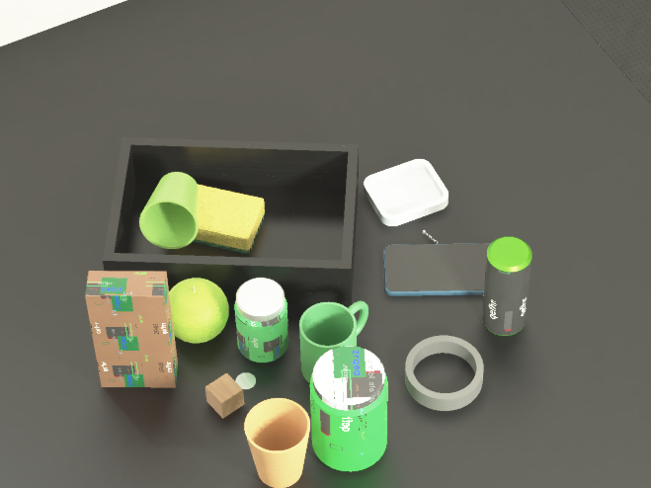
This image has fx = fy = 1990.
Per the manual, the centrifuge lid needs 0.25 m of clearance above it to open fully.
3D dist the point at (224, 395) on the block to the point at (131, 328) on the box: 0.14 m
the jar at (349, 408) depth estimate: 2.2 m
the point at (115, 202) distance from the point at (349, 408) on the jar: 0.45 m
